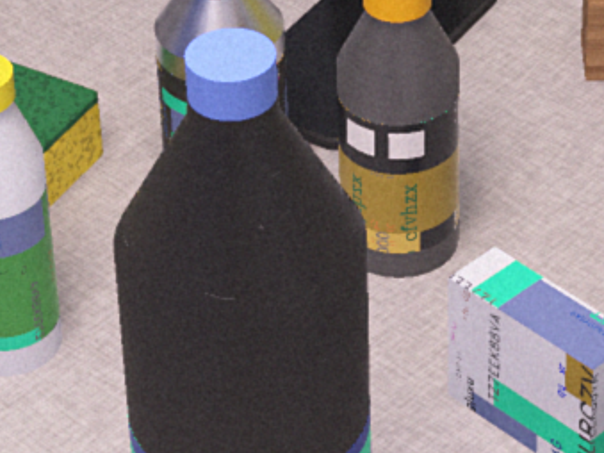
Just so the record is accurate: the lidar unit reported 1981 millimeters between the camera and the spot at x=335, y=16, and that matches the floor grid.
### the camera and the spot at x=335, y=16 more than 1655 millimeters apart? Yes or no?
yes

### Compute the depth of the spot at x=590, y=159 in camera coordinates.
1869 millimeters

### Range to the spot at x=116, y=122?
1914 millimeters

